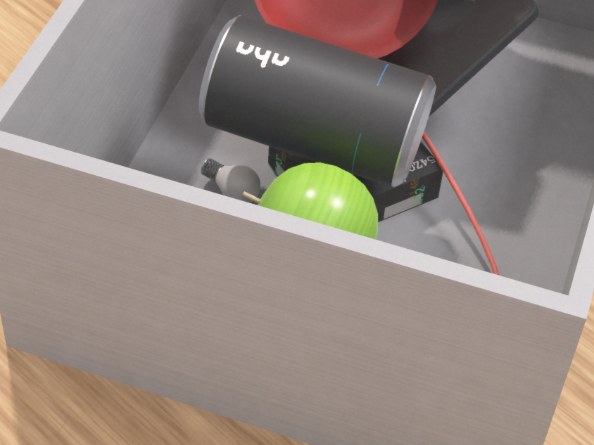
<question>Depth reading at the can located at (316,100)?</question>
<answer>It's 76cm away.</answer>
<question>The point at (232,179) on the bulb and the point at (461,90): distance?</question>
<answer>About 18.7cm apart.</answer>
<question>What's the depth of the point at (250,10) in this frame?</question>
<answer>The depth is 98.4cm.</answer>
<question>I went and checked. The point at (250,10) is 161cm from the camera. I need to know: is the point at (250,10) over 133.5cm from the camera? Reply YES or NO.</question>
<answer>YES</answer>
